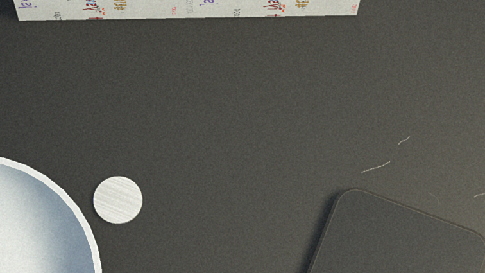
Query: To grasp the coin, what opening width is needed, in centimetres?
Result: Roughly 2.2 centimeters.
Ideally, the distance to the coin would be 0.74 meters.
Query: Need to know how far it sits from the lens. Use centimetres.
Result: Roughly 73.1 centimeters.
